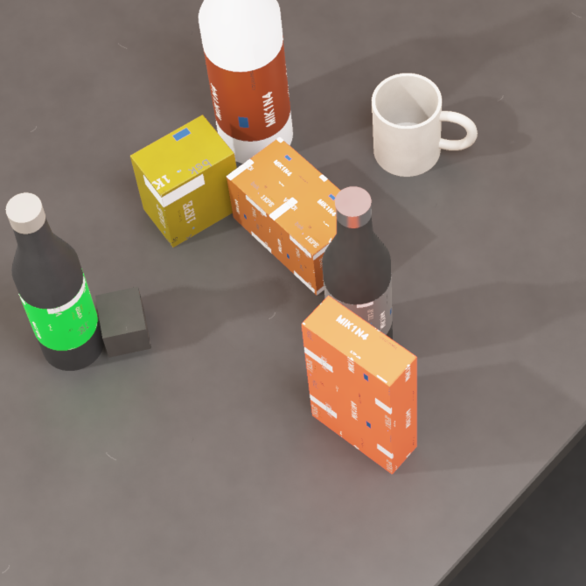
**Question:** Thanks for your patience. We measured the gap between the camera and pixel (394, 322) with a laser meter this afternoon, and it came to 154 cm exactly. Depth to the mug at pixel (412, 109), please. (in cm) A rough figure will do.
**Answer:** 164

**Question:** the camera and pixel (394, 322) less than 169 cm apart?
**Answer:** Yes.

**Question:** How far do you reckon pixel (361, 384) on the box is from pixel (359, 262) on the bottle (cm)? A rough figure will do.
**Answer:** 11

